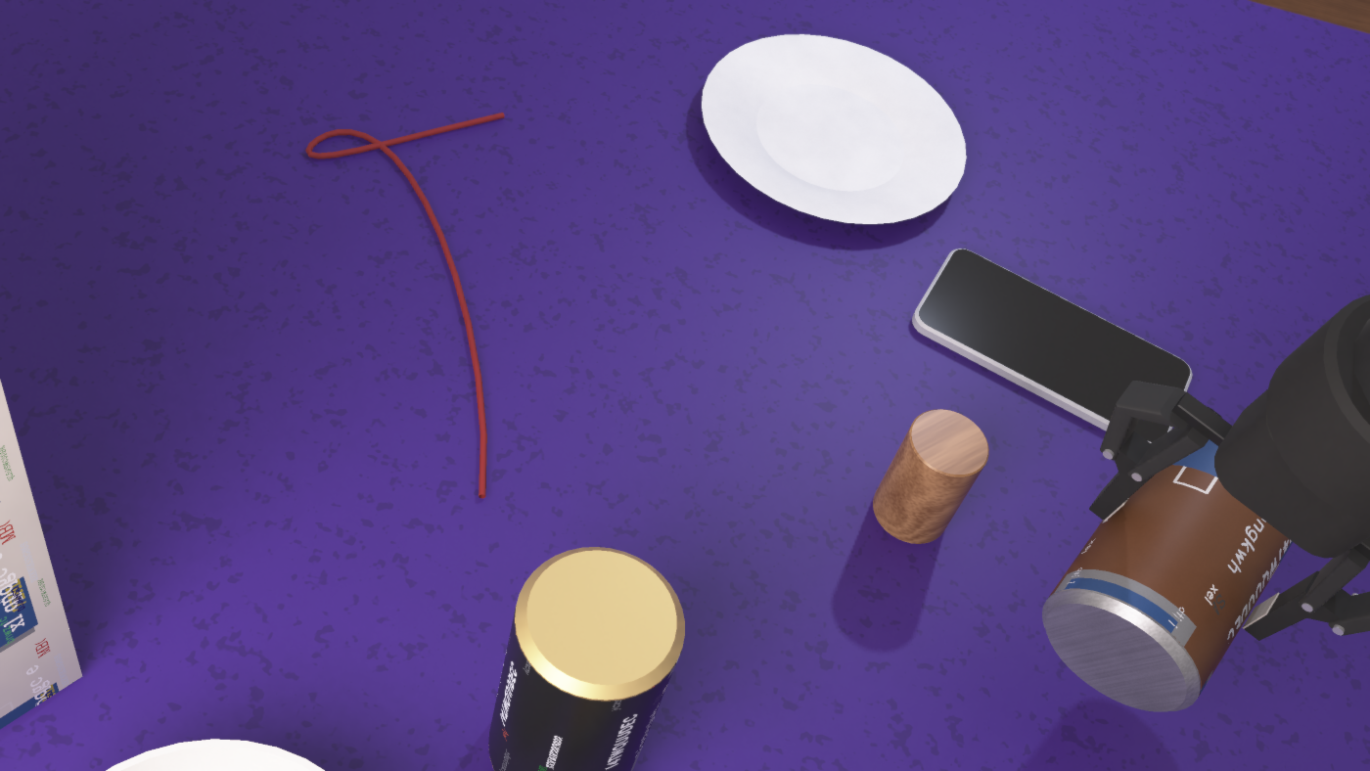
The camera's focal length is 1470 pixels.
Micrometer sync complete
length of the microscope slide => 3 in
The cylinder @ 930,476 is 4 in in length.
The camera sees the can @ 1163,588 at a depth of 33.6 in.
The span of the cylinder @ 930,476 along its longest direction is 4 in.
